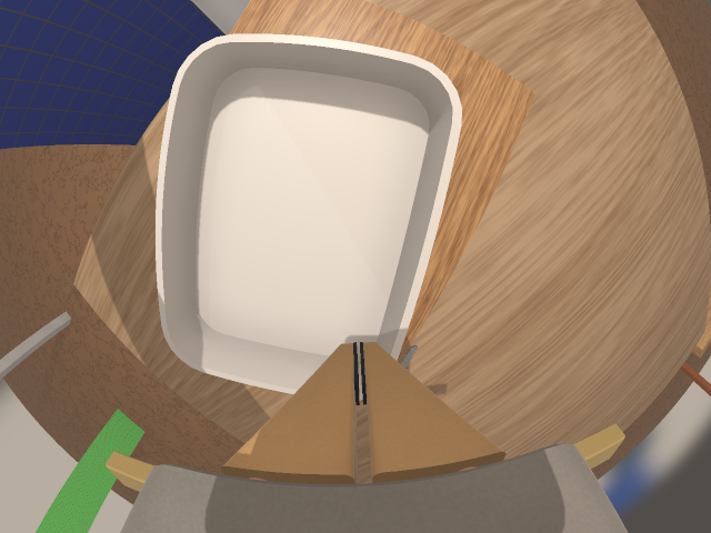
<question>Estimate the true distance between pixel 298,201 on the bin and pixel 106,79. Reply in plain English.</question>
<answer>Around 557 mm, point to point.</answer>
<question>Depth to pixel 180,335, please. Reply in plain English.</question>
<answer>216 mm or so.</answer>
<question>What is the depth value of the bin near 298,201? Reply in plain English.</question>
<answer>The camera is 224 mm from the bin near 298,201.</answer>
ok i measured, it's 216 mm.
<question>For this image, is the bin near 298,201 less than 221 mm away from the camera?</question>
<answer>yes</answer>
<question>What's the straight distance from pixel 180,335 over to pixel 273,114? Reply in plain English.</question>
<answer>Straight line: 199 mm.</answer>
